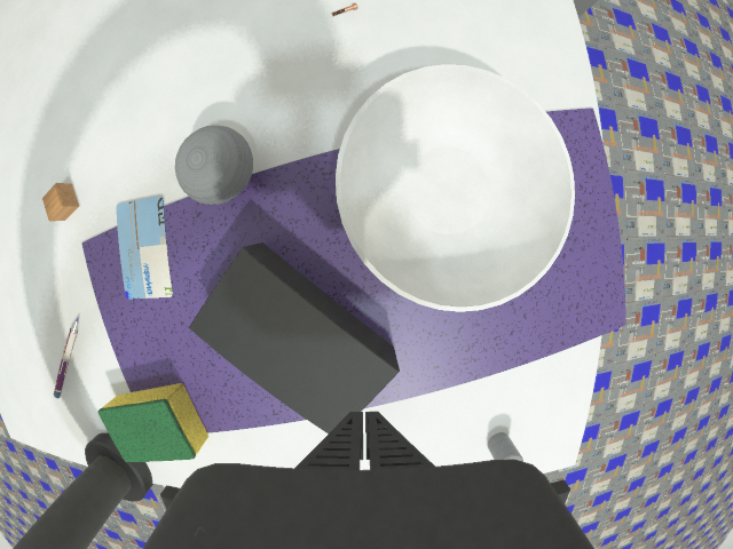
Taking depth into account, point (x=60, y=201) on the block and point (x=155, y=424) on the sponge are 22 cm apart.
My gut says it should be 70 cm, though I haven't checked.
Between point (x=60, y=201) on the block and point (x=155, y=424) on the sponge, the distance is 22 cm.
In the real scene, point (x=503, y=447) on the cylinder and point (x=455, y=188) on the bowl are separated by 23 cm, point to point.
